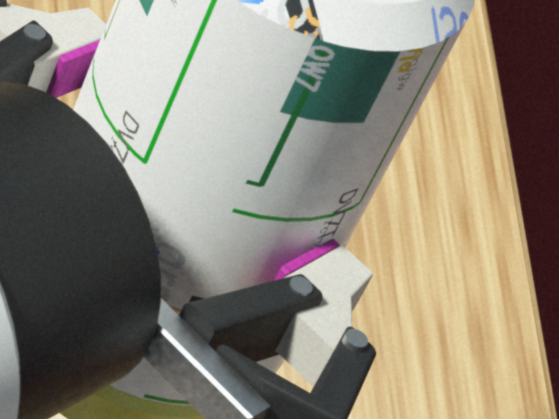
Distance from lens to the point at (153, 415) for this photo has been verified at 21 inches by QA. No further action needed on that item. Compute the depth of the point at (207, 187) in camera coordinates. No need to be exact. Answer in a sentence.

It's 19 inches away.

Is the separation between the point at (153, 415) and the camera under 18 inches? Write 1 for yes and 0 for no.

0

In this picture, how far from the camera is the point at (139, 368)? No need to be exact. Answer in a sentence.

The camera is 20 inches from the point at (139, 368).

